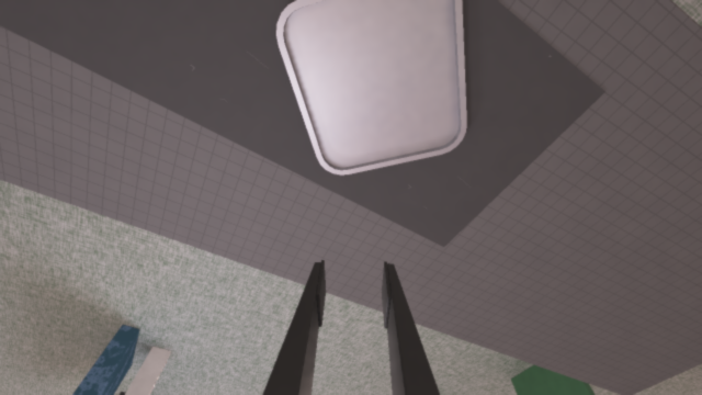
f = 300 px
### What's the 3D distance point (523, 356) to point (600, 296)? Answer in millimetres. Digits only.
197

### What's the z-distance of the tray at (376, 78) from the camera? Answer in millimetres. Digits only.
313

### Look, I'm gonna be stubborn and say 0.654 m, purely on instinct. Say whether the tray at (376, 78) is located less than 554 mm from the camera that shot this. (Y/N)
Y

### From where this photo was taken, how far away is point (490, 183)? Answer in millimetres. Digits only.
385

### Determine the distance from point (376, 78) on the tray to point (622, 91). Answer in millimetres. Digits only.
264

